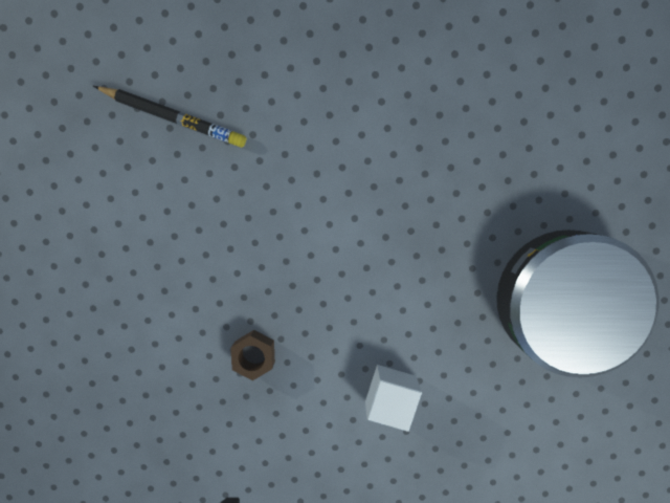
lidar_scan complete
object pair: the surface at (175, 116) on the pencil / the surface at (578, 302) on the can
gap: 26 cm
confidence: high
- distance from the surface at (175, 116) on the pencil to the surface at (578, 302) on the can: 26 cm.
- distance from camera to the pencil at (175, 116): 30 cm.
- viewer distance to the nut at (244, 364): 32 cm.
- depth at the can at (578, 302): 28.3 cm.
